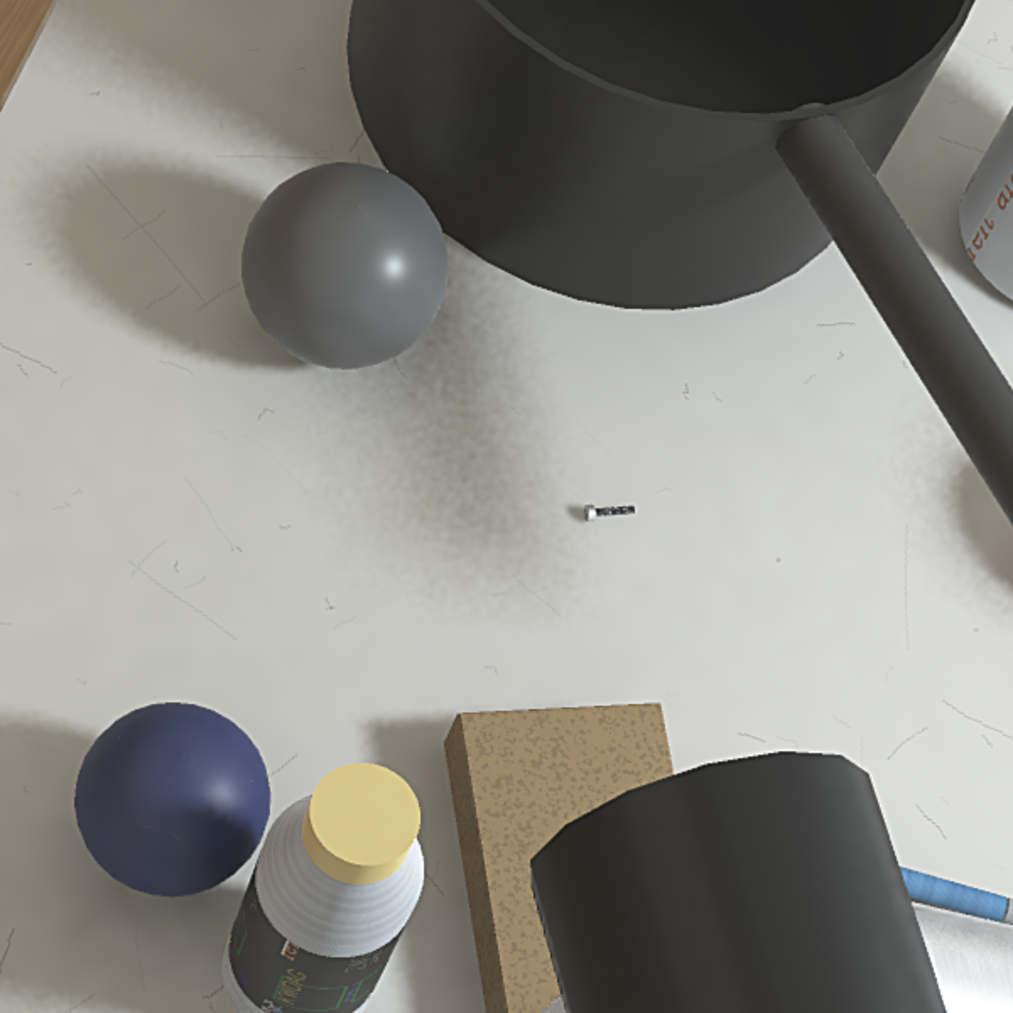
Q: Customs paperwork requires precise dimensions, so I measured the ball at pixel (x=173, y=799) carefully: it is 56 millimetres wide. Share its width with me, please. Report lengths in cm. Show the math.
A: Real size ≈ 5.6 cm (given)
There's nothing to calculate: the width is 5.6 cm.
